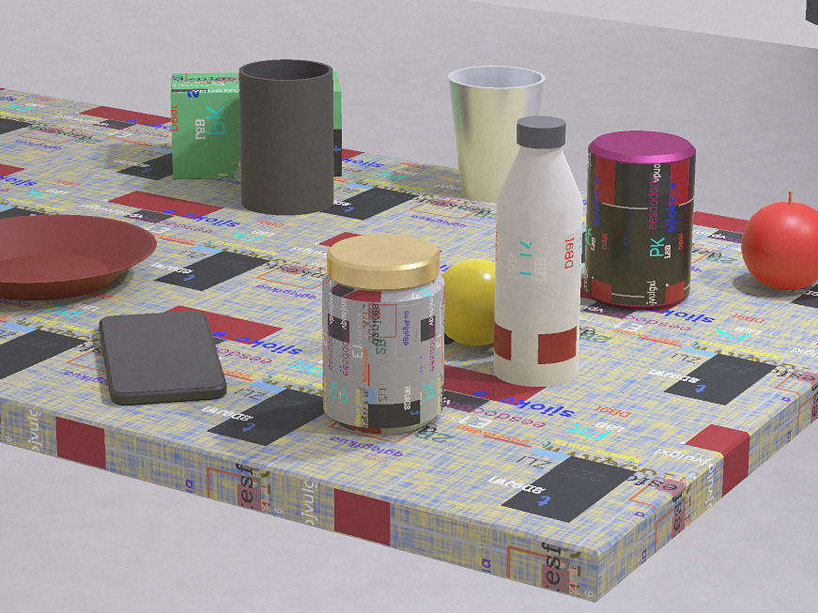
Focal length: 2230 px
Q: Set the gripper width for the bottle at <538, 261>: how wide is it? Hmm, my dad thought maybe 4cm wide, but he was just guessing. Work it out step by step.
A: Distance ~ 137.2 cm
Edges: (495, 250), (580, 252)
Size in the image = sqrt((580 - 495)**2 + (252 - 250)**2) = 85 px
Actual size = distance * size in the image / focal length = 137.2 * 85 / 2230 = 5.2 cm
